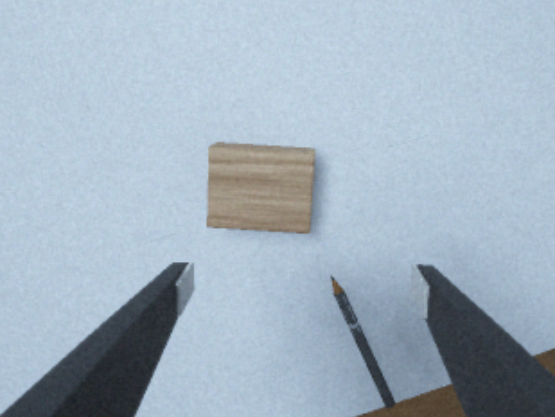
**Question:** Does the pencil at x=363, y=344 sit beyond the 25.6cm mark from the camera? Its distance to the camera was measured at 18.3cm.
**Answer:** No

